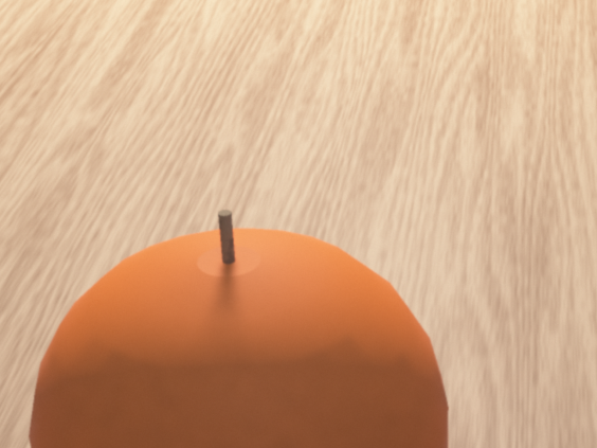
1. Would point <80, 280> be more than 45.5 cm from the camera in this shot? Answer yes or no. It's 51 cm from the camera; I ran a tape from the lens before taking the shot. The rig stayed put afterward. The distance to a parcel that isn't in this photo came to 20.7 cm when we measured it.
Yes.
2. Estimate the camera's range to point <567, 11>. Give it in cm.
Approx. 72.6 cm.
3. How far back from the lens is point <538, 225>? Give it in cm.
Approx. 53 cm.
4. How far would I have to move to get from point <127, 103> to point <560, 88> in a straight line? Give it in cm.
Approx. 18.8 cm.
